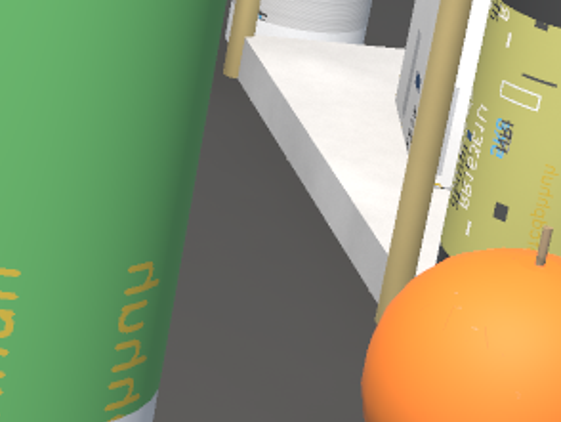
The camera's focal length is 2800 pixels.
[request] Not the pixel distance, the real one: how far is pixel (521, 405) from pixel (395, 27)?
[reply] I'd say 18.9 inches.
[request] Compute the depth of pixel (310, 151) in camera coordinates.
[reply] I'd estimate 37.3 inches.
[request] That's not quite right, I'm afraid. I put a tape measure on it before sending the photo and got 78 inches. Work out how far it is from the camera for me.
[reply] No need to estimate: it's 78 inches.
